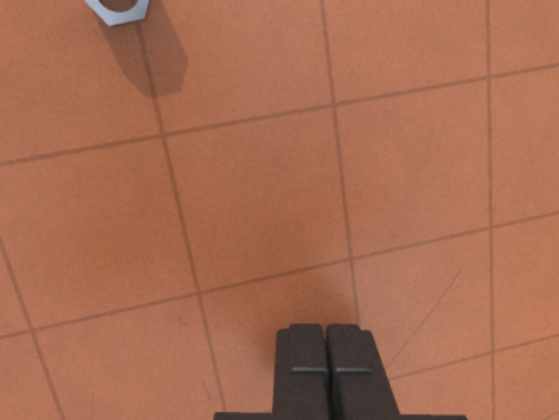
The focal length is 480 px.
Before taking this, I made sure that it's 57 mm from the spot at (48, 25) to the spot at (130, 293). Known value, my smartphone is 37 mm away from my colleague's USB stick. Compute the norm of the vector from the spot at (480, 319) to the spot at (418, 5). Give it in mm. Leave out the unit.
81
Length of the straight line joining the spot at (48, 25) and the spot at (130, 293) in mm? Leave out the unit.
57
